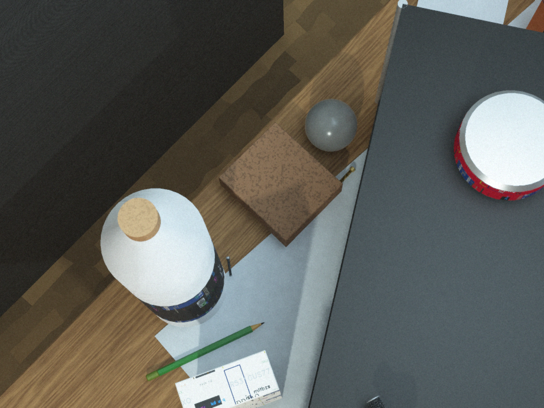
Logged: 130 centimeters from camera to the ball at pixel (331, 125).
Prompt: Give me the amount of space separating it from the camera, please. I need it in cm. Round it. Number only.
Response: 130

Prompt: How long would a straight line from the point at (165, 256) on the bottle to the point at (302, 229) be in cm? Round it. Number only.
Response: 39

